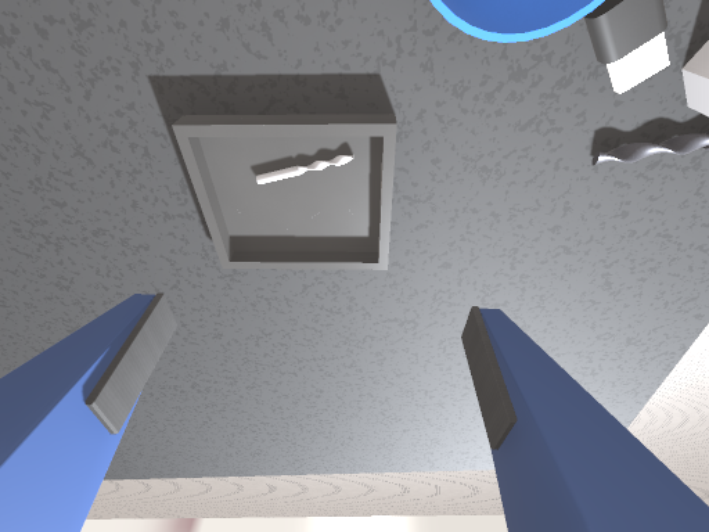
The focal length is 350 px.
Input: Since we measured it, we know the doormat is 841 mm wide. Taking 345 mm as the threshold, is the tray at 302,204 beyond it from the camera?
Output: Nope
